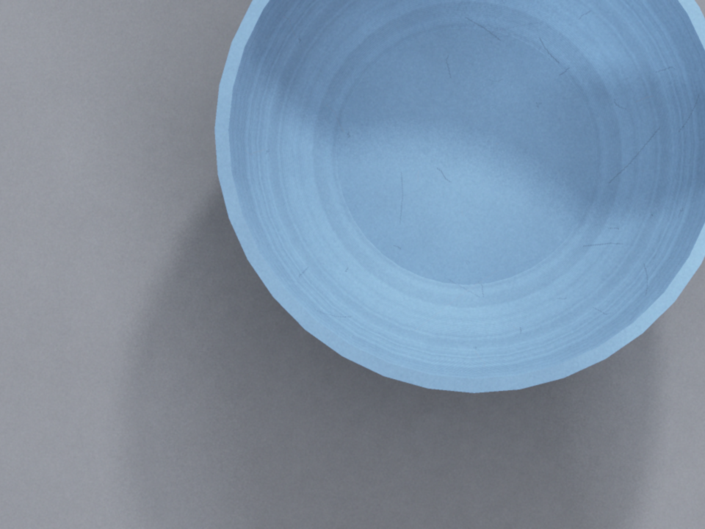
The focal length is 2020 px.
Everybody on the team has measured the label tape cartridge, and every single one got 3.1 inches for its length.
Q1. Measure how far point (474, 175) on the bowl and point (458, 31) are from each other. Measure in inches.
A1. 1.3

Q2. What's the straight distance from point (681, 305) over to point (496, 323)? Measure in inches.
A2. 1.8

